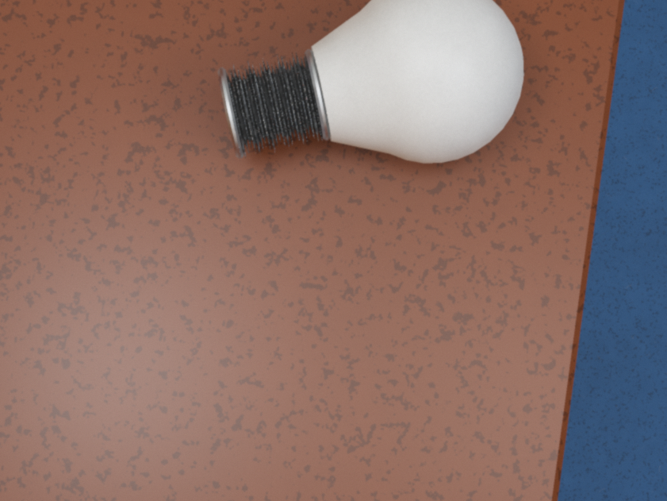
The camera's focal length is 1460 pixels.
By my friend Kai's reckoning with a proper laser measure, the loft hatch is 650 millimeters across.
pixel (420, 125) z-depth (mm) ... 377
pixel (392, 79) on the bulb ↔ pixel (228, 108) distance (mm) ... 44
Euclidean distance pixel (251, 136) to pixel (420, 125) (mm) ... 47
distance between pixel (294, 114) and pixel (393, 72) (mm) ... 29
